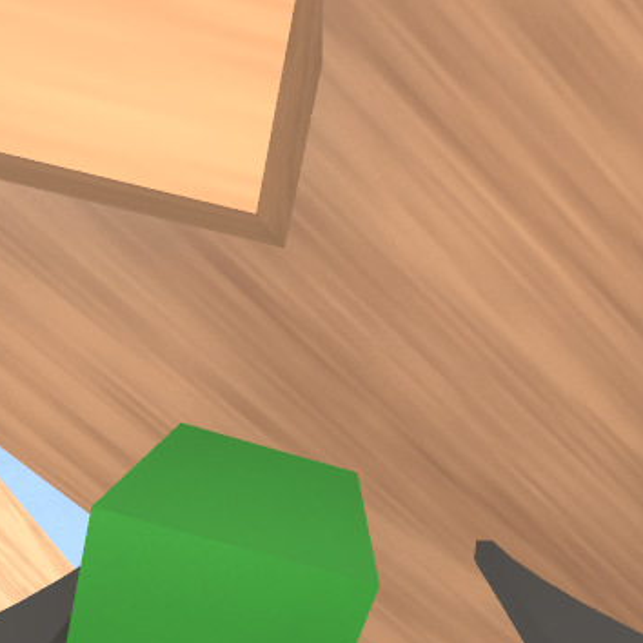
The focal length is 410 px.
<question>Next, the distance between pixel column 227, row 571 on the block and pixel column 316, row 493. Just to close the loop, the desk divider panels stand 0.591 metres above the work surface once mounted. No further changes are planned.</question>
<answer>A straight line from pixel column 227, row 571 on the block to pixel column 316, row 493 would be 0.023 metres long.</answer>
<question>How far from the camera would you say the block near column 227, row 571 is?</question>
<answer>The distance from the camera to the block near column 227, row 571 is 0.048 metres.</answer>
